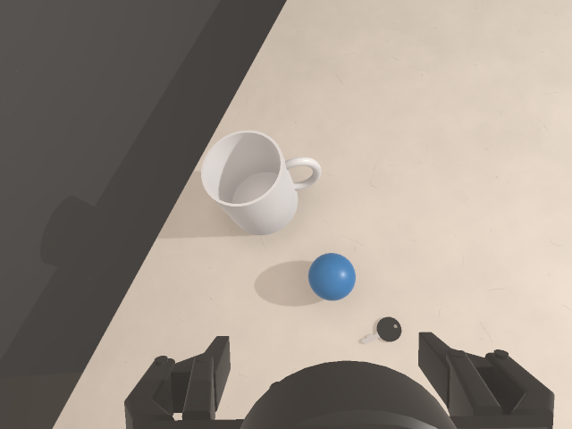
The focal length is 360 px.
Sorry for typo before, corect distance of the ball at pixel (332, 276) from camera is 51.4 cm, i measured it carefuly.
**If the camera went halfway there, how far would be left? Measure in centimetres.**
25.7 cm

